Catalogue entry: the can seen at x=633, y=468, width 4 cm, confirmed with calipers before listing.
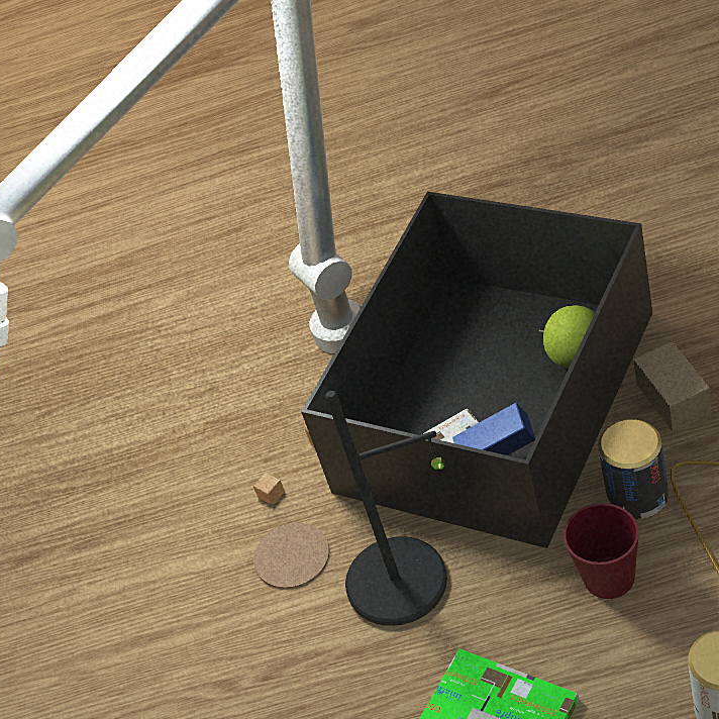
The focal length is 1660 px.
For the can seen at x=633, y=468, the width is 4 cm.
